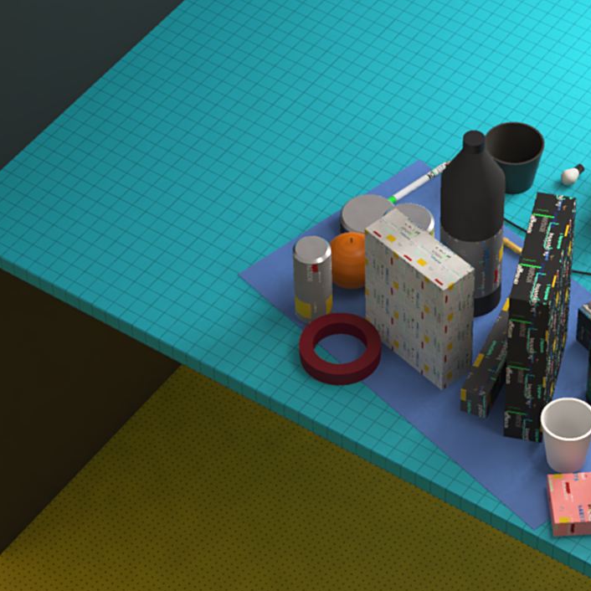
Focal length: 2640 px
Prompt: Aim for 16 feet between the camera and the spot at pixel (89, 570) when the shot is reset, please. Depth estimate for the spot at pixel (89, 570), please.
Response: 14.5 feet

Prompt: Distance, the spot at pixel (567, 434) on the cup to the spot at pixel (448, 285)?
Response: 0.9 feet

